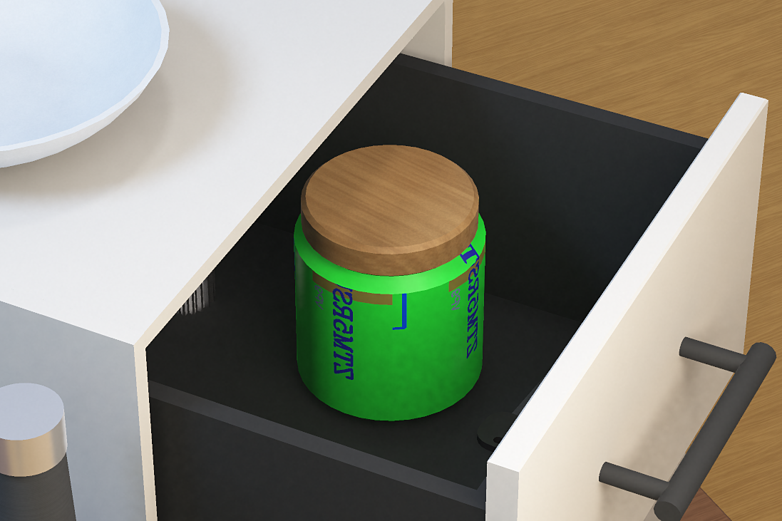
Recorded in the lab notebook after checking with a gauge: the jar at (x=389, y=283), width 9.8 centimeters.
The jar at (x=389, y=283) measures 9.8 centimeters across.
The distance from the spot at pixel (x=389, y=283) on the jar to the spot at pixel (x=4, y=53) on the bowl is 22.8 centimeters.
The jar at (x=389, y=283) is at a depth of 145.6 centimeters.
